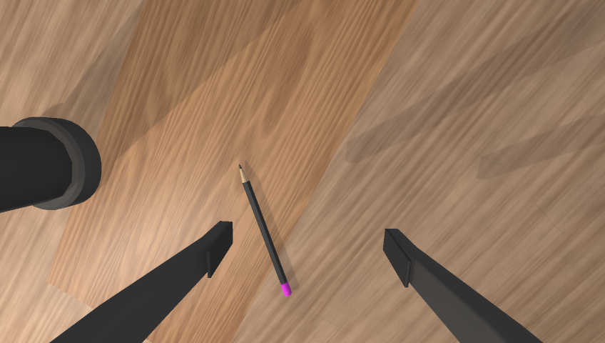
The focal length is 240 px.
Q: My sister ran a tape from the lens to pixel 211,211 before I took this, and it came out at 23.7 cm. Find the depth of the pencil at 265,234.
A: Approximately 22.7 cm
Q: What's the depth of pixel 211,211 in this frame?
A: 23.7 cm
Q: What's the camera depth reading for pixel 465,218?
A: Approximately 21.2 cm
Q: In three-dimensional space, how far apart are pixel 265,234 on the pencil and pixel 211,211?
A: Approximately 5.9 cm
